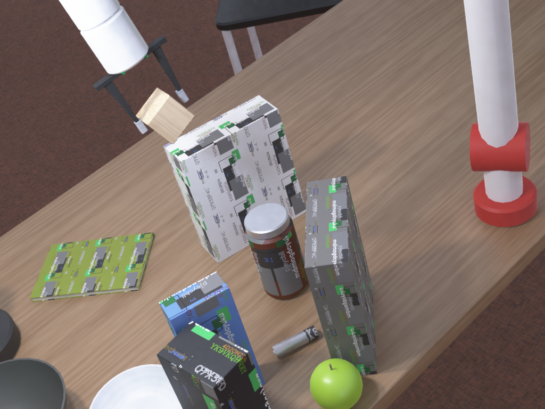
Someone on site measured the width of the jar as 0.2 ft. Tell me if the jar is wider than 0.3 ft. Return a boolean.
false

